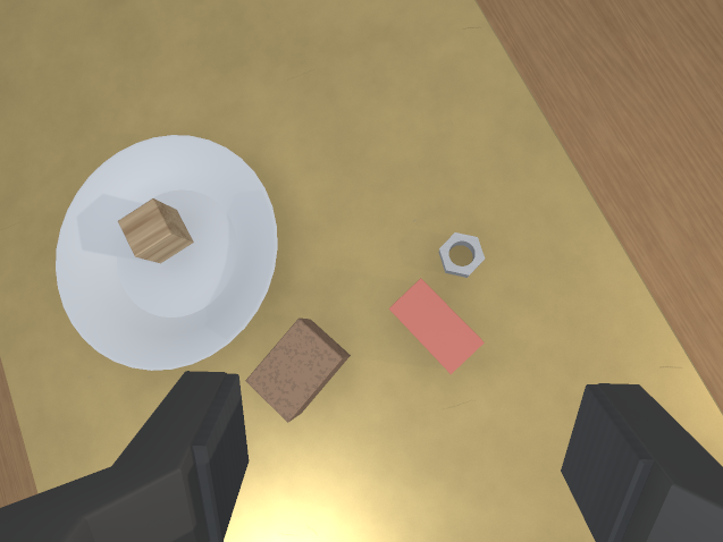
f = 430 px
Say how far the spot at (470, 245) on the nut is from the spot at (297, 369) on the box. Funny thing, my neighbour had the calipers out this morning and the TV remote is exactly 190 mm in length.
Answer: 170 mm
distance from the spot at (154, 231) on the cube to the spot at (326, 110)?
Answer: 188 mm
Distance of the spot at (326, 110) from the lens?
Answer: 397 mm
